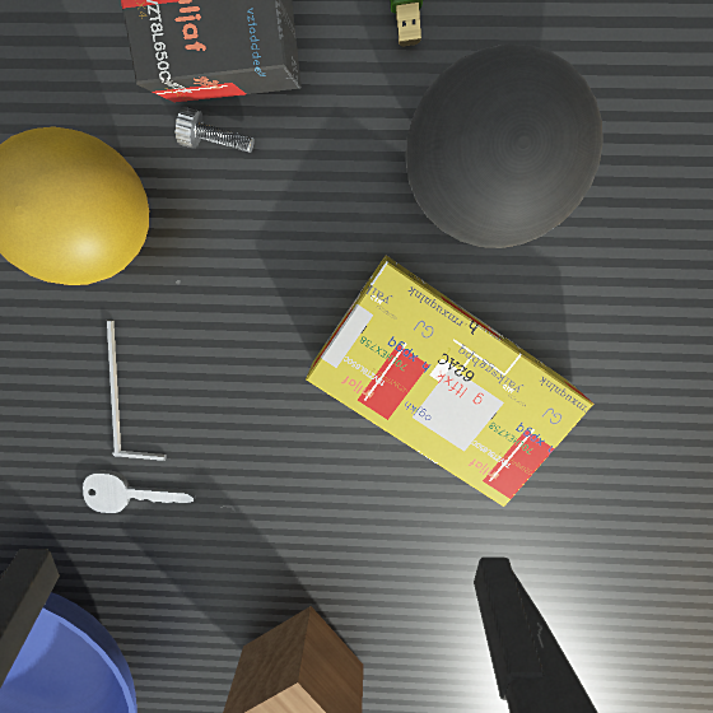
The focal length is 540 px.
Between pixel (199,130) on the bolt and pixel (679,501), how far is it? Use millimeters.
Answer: 270 mm
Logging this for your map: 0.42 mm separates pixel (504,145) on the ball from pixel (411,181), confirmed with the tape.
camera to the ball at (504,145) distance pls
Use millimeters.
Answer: The camera is 155 mm from the ball at (504,145).
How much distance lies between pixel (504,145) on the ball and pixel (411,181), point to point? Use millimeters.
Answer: About 37 mm, going by the photo. Is 0.42 mm a typo?
